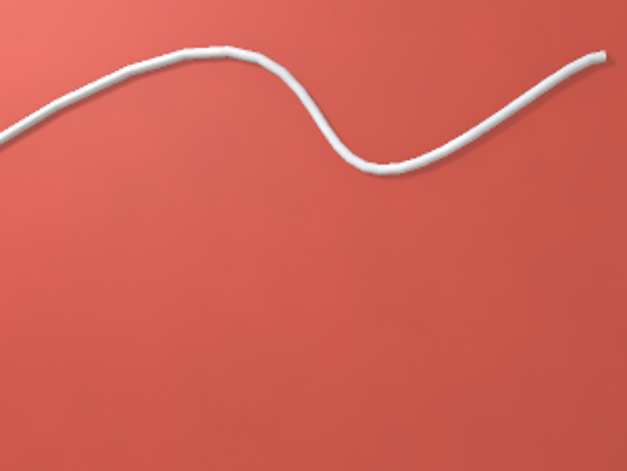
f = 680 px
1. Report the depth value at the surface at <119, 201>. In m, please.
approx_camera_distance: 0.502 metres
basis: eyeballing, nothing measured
approx. 0.425 metres
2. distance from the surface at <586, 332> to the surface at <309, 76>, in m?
approx. 0.215 metres
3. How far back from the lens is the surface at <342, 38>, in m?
approx. 0.411 metres
